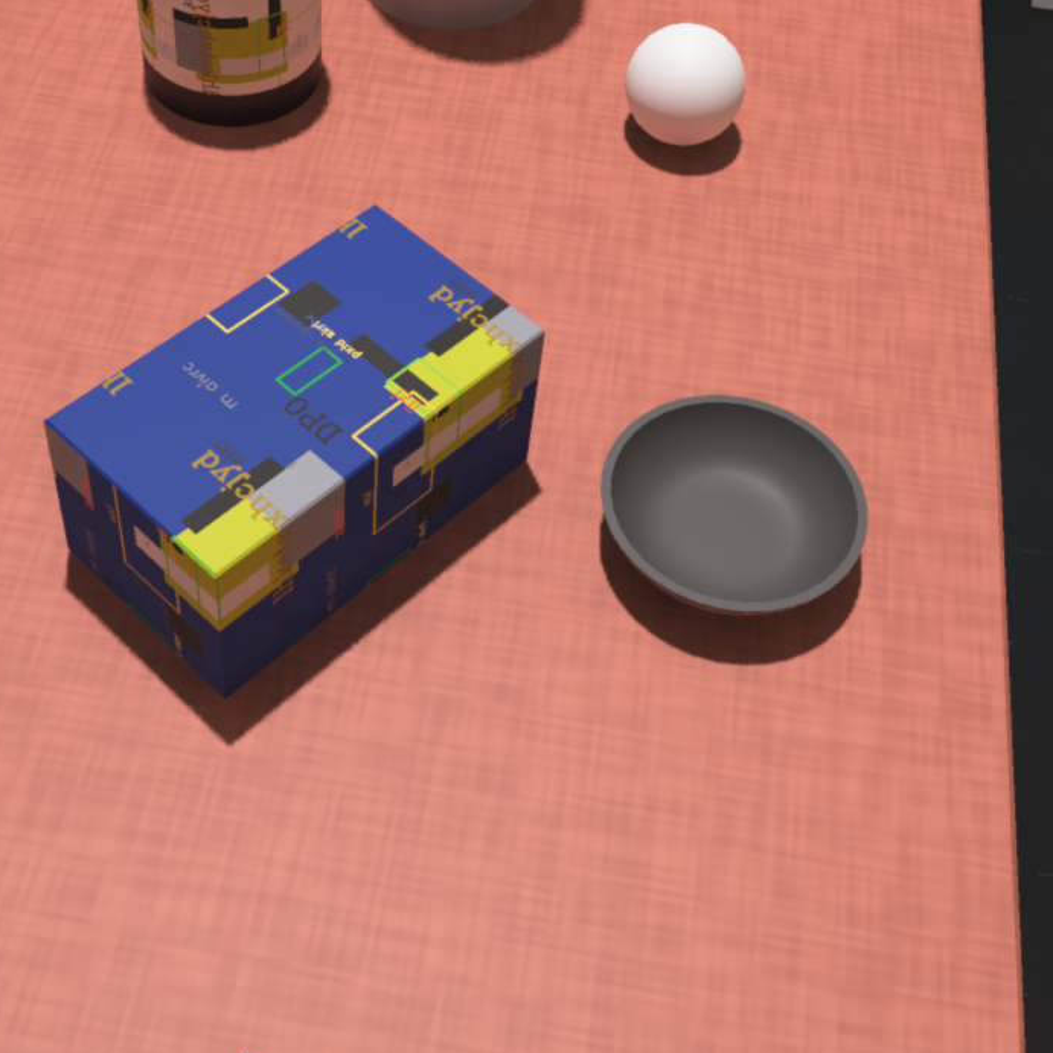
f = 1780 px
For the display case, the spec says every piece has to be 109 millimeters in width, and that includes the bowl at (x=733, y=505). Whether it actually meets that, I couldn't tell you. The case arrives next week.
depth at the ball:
617 millimeters
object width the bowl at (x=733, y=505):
78 millimeters
